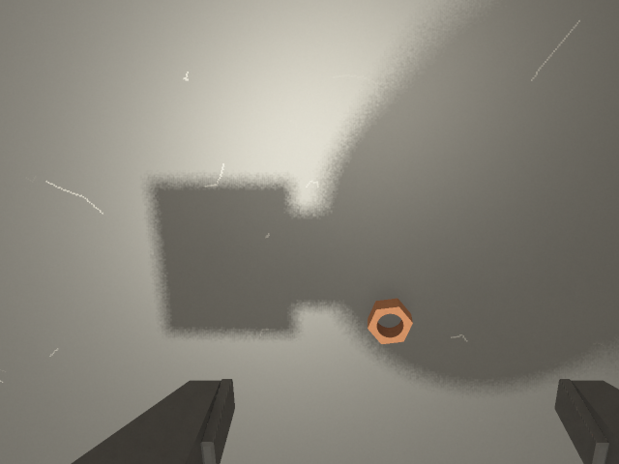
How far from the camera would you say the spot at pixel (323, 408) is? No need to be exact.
about 15 cm

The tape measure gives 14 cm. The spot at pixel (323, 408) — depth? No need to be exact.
14 cm

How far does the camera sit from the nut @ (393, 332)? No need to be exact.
about 13 cm

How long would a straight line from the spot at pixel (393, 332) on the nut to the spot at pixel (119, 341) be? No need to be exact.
about 6 cm

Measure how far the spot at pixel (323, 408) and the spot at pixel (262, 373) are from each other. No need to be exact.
about 2 cm

